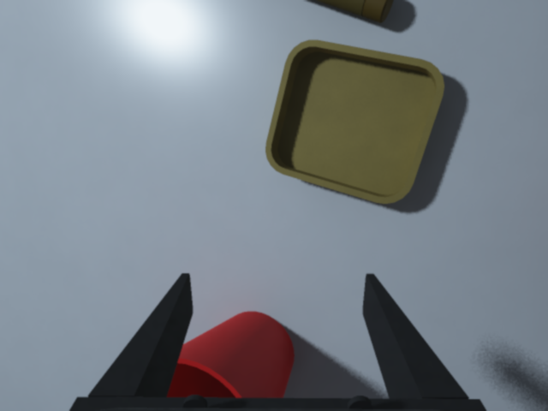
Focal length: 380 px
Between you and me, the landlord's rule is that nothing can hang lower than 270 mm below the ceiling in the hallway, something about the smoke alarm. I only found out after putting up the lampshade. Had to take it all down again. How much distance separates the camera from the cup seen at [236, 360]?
approx. 220 mm
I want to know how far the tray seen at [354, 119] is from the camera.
approx. 252 mm
